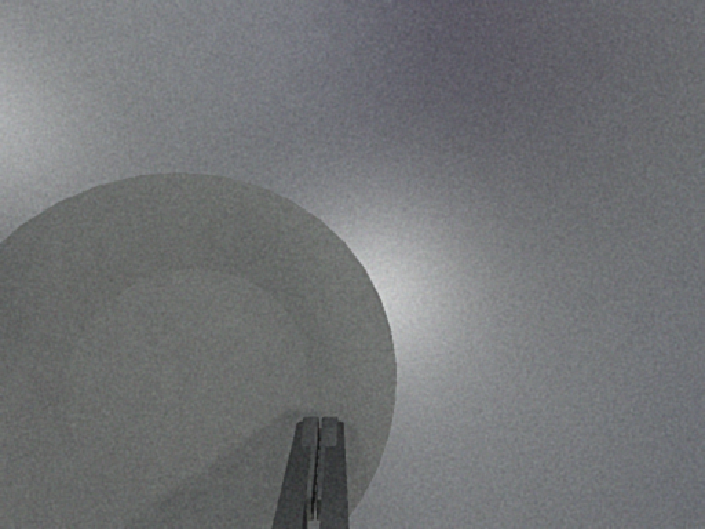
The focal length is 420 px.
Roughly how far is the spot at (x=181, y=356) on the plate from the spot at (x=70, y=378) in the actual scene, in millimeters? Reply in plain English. approx 35 mm
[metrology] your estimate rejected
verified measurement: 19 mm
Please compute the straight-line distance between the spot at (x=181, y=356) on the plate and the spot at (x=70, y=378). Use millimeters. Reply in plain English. 19 mm, as you mentioned.
